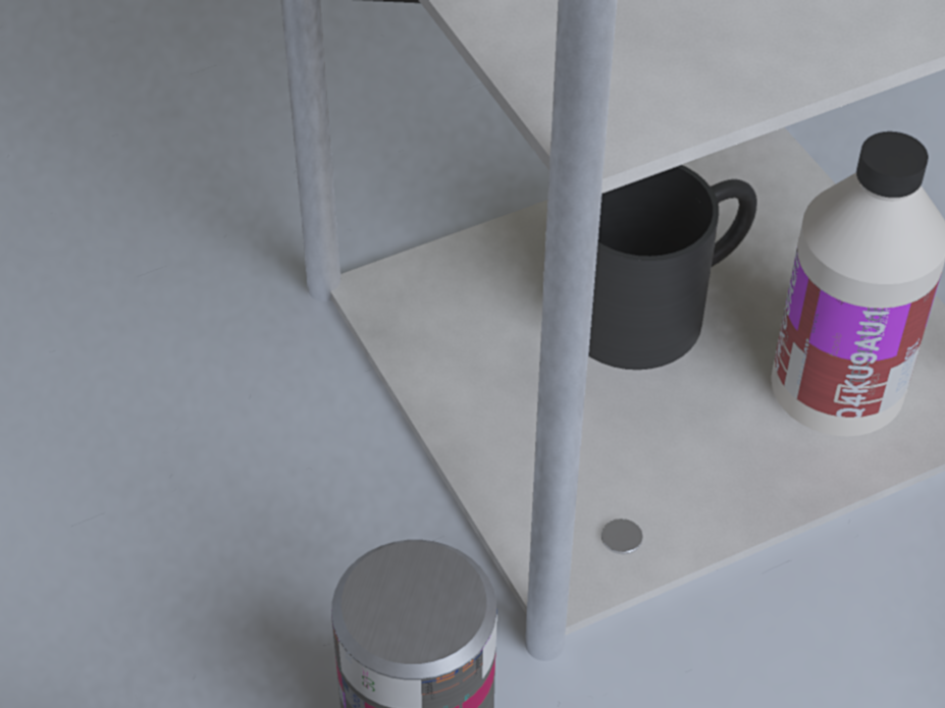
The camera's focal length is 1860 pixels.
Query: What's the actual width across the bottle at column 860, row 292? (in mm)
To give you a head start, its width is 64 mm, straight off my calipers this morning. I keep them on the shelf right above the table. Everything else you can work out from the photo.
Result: 64 mm
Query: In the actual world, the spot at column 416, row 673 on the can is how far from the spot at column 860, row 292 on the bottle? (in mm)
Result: 280 mm
